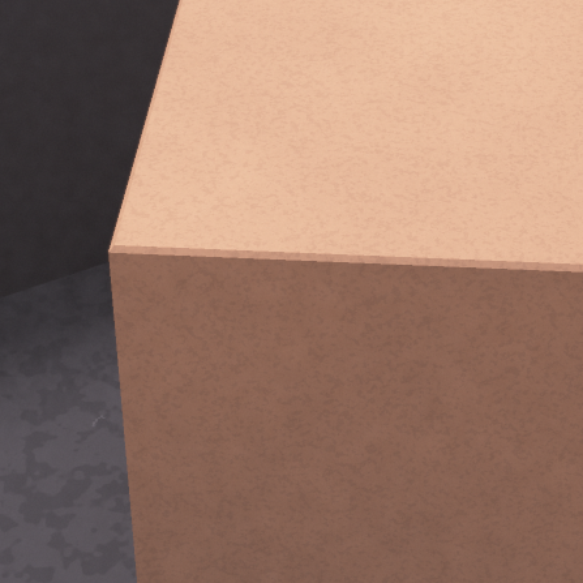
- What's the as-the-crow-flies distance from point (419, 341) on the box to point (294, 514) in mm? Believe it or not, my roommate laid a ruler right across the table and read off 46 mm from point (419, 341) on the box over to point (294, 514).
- 46 millimeters
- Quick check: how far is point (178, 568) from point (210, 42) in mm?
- roughly 102 millimeters
